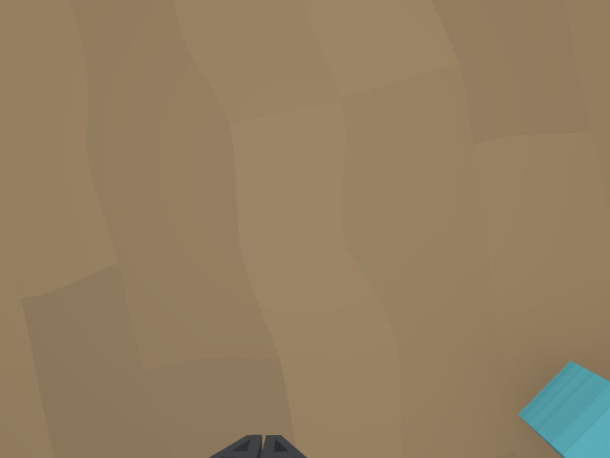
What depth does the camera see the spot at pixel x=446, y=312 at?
6 inches
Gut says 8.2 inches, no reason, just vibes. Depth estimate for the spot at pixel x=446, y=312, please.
6 inches
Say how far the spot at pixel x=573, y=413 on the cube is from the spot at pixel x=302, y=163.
4.6 inches
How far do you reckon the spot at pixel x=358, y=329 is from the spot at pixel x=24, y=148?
5.1 inches
